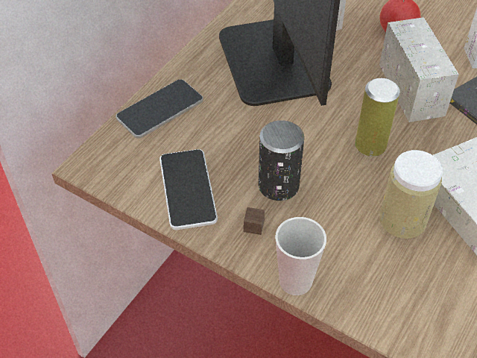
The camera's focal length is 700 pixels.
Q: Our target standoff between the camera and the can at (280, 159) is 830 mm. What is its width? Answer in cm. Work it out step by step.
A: Distance ≈ 104.9 cm
Opposite edges: (258, 159), (301, 161)
Apparent size = sqrt((301 - 258)^2 + (161 - 159)^2) = 43 px
Actual size = distance * apparent size / focal length = 104.9 * 43 / 700 = 6.4 cm
